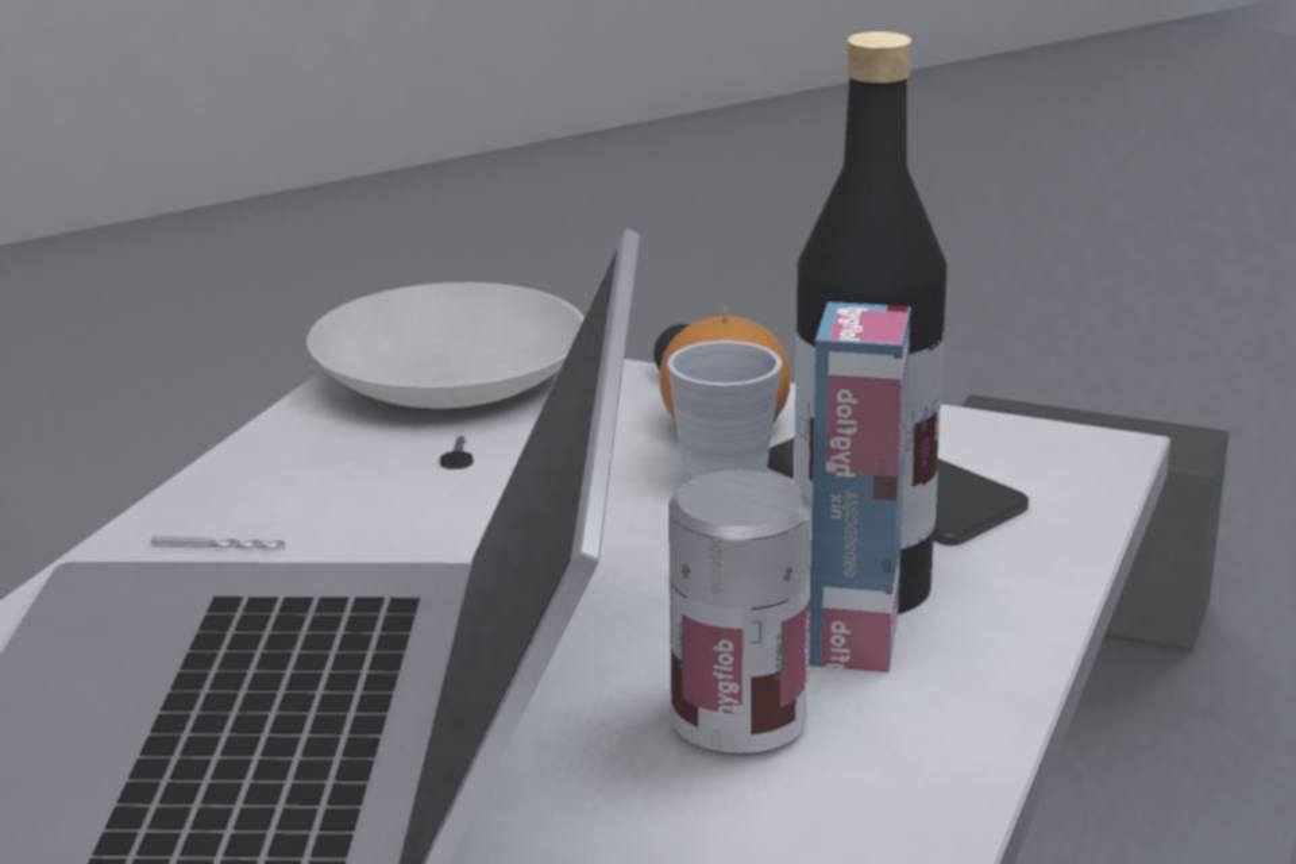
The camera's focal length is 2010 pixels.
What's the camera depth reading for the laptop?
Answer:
100.2 cm
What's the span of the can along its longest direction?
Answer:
13.3 cm
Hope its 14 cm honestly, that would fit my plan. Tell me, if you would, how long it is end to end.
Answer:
13.3 cm
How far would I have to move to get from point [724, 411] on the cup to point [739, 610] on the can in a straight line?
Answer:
25.4 cm
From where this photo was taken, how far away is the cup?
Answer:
114.9 cm
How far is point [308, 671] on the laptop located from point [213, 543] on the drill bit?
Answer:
17.4 cm
